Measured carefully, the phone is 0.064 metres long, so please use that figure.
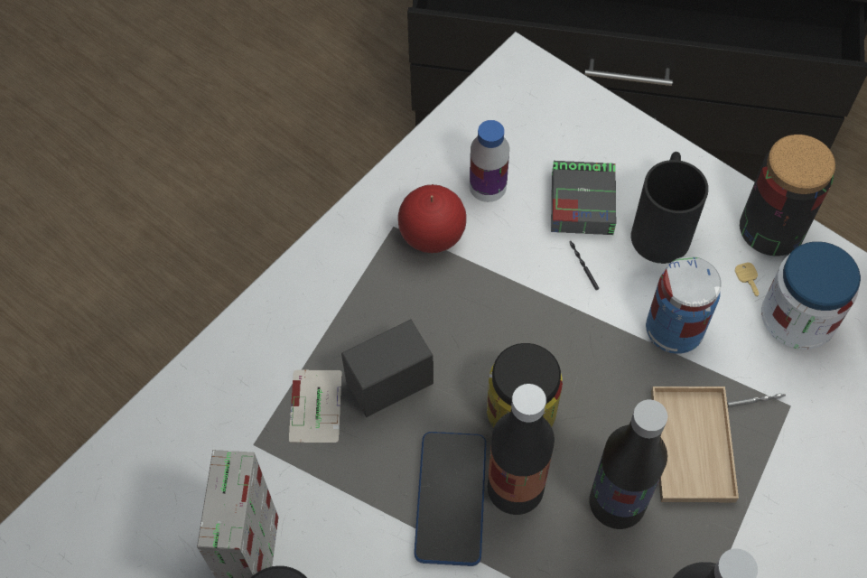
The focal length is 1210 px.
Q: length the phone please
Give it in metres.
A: 0.064 metres
